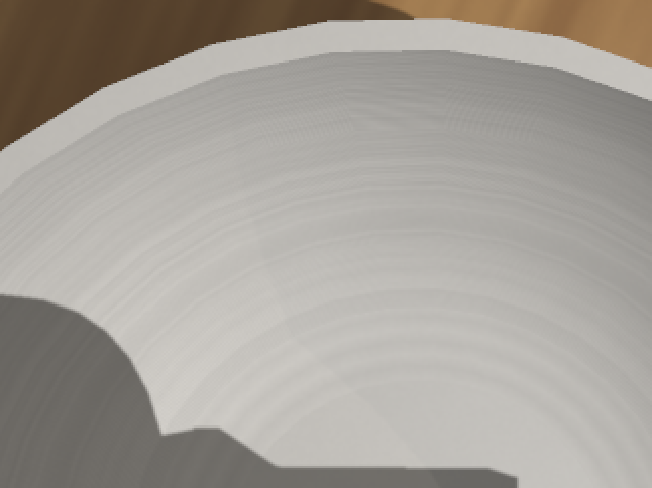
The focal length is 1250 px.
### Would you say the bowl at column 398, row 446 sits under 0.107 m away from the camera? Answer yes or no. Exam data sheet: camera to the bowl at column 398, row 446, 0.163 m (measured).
no

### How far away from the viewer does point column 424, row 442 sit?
The depth is 0.163 m.

